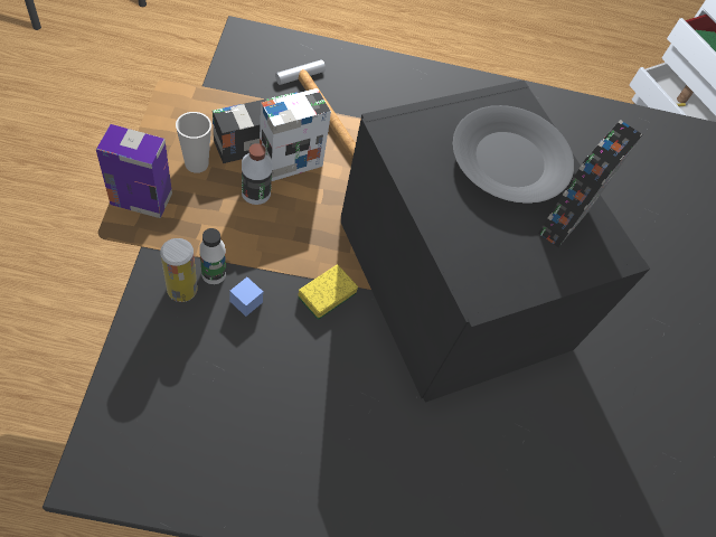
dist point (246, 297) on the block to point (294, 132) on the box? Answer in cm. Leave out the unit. 32.5
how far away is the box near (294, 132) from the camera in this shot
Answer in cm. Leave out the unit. 134.9
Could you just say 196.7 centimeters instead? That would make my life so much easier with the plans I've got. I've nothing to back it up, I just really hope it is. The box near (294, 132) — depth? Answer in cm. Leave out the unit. 134.9
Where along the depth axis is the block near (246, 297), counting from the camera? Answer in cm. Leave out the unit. 126.1
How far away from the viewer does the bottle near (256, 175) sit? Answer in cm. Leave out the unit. 133.5
